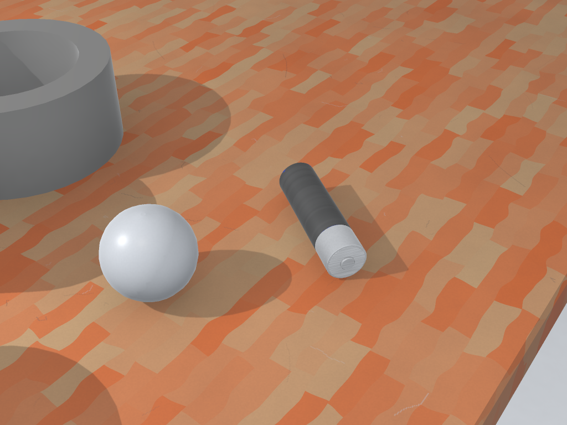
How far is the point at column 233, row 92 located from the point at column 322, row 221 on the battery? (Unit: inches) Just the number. 6.2
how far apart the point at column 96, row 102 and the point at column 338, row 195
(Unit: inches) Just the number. 5.1
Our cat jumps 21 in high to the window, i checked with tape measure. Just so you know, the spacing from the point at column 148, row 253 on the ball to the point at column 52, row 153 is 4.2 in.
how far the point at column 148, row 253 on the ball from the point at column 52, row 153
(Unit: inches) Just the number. 4.2
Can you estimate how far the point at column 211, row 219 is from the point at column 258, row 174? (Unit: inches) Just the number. 1.7
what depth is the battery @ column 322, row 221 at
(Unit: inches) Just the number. 12.3
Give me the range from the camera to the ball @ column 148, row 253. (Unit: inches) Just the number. 10.8
